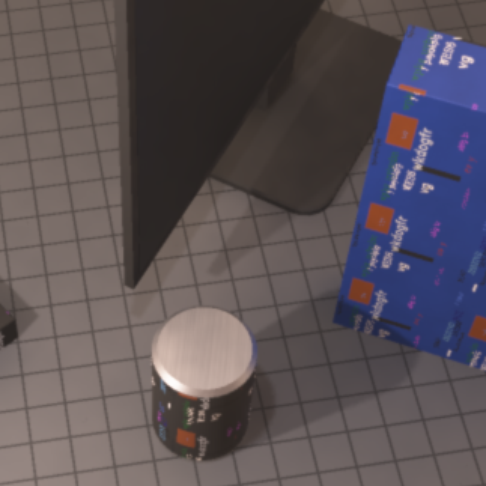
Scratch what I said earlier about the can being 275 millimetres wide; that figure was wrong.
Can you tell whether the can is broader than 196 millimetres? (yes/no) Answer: no
